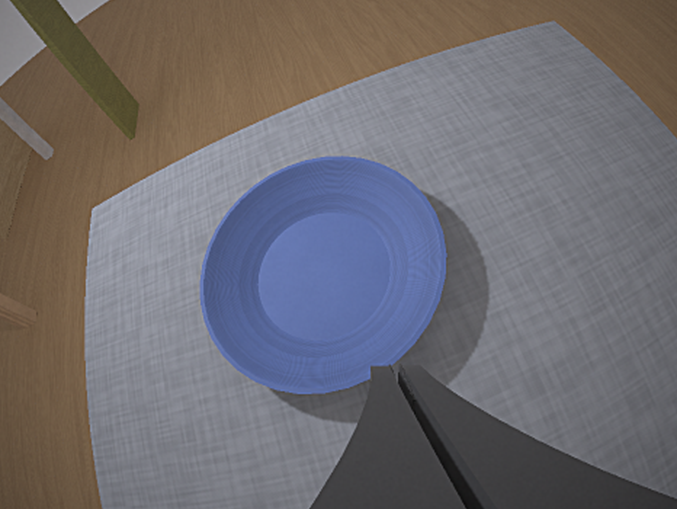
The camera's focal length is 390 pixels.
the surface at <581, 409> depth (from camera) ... 18 centimeters
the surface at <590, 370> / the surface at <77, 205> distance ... 194.4 centimeters
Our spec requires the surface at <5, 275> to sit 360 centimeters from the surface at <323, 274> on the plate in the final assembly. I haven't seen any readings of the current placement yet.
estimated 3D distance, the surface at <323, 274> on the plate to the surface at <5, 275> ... 214.6 centimeters
